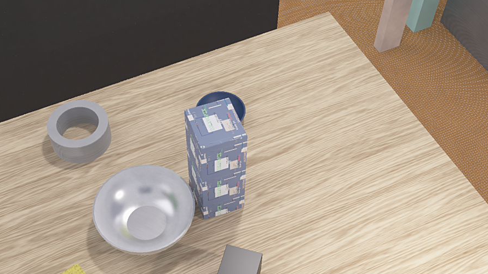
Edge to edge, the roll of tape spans 10.6 cm.
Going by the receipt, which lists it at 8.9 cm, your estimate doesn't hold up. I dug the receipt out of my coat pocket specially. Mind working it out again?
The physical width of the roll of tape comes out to 8.9 cm.
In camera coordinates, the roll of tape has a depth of 106.5 cm.
